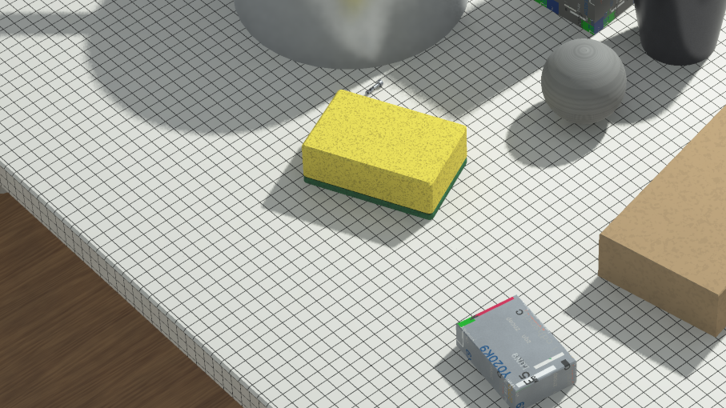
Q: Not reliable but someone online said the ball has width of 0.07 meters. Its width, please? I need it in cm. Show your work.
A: Depth: about 240.2 cm
Edge pixels: (553, 51), (613, 111)
Span in the image = sqrt((613 - 553)^2 + (111 - 51)^2) = 85 px
Focal length: about 3110 px
Real span = depth * span in the image / focal length = 240.2 * 85 / 3110 = 6.6 cm
